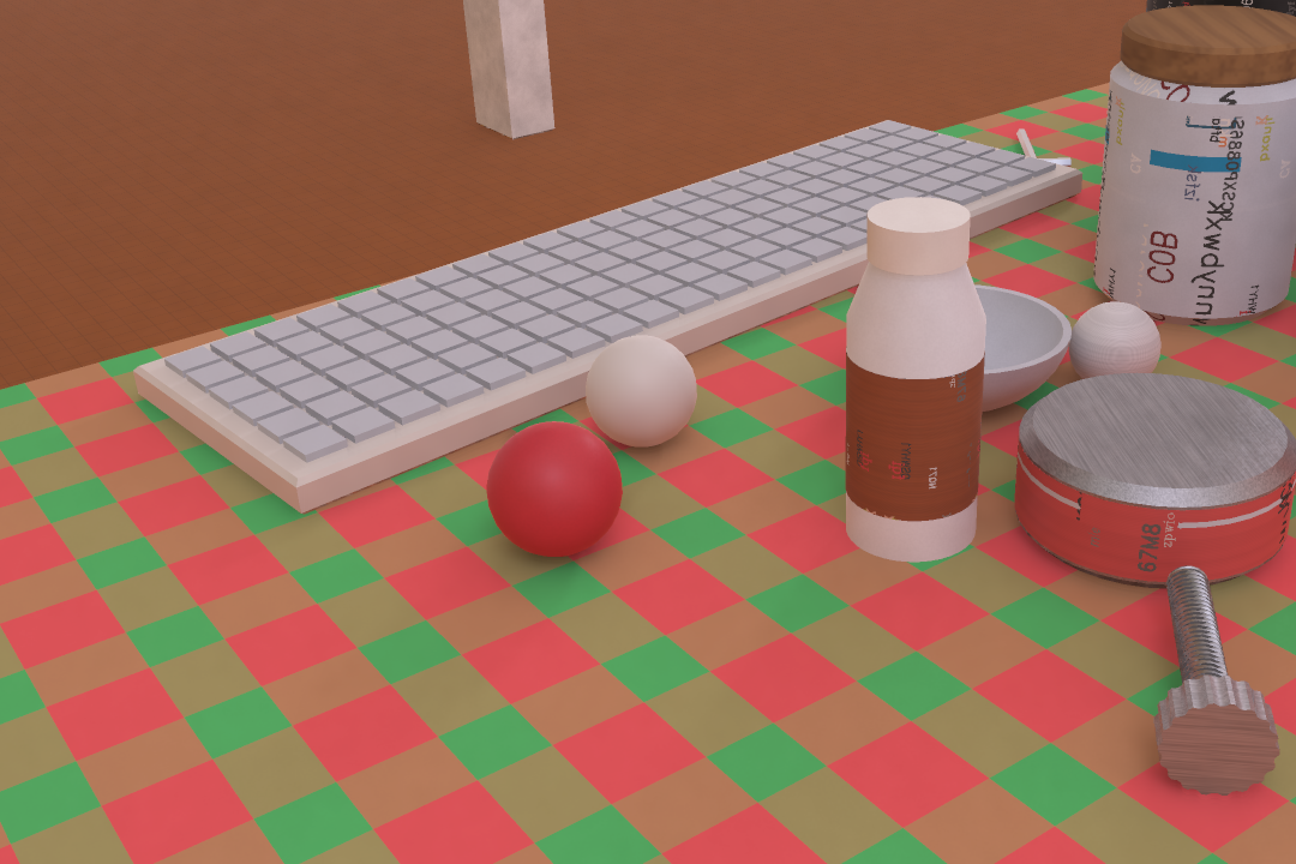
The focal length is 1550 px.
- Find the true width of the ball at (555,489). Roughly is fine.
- Somewhere near 4 centimetres.
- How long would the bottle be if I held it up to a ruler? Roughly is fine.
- 11 centimetres, roughly.
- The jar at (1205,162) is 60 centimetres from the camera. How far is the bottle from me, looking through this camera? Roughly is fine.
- It's 46 centimetres away.
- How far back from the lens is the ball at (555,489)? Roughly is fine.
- It's 47 centimetres away.
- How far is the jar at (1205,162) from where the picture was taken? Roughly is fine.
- I'll go with the given 60 centimetres.
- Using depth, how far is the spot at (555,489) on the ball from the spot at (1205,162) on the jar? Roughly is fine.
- I get 30 centimetres.
